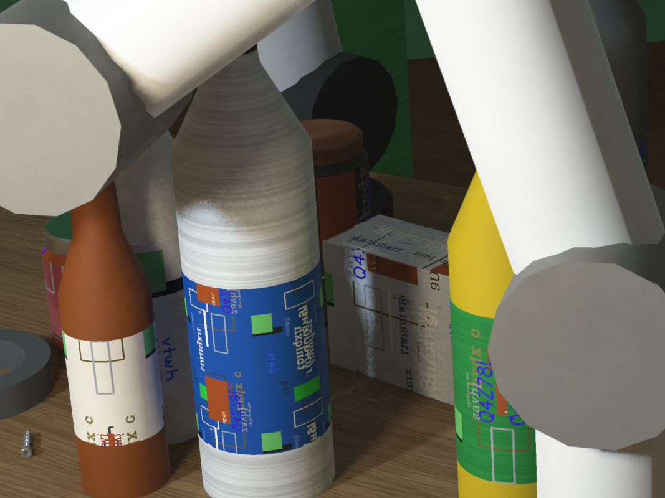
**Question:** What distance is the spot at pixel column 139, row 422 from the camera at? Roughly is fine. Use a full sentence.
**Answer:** The distance from the camera to the spot at pixel column 139, row 422 is 50 in.

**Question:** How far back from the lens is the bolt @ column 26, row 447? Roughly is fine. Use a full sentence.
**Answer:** Relative to the camera, the bolt @ column 26, row 447 sits at a depth of 53 in.

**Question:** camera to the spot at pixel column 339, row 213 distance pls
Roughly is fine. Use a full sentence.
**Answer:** Relative to the camera, the spot at pixel column 339, row 213 sits at a depth of 58 in.

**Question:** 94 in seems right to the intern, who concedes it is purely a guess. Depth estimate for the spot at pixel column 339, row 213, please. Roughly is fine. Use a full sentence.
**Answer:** The z-distance from the camera to the spot at pixel column 339, row 213 is 58 in.

